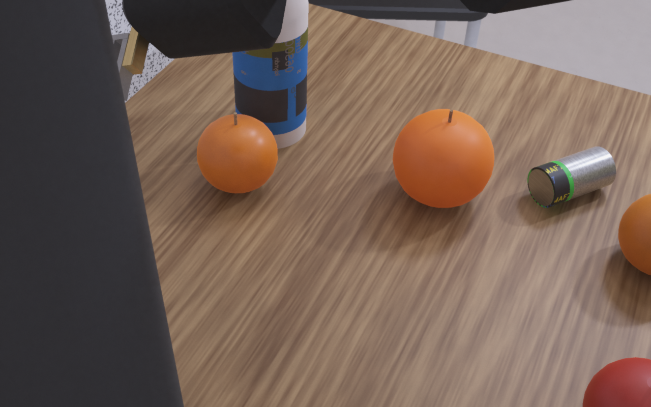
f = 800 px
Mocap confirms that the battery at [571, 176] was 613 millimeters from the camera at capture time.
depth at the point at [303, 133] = 684 millimeters
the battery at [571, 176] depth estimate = 613 millimeters
